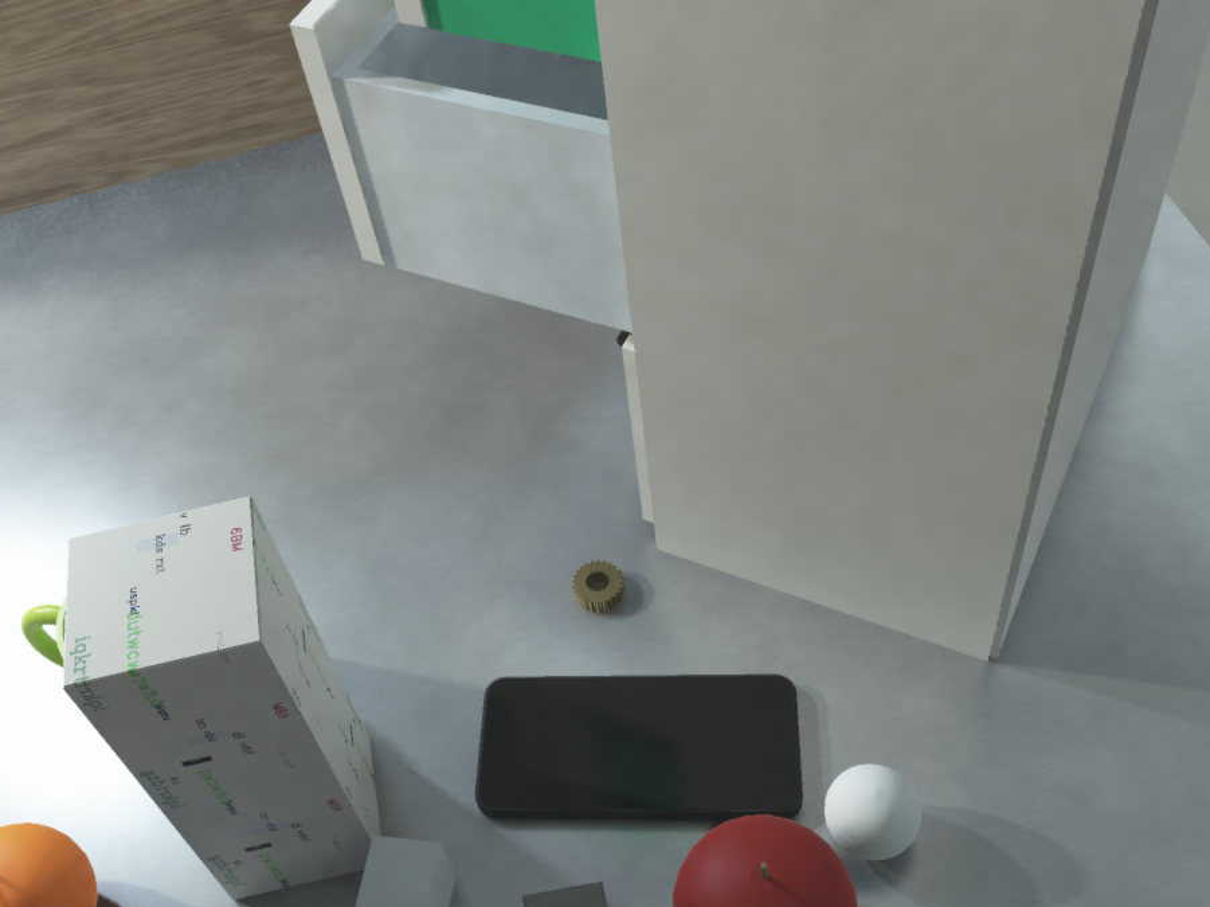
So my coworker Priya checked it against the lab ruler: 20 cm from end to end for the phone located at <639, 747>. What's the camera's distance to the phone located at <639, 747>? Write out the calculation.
True size ~ 20.0 cm, as given
Edges: (480, 747), (799, 747)
Size in the image = 799 - 480 = 319 px
Focal length ~ 1380 px
Distance from the camera = focal length * true size / size in the image = 1380 * 20.0 / 319 = 86.5 cm
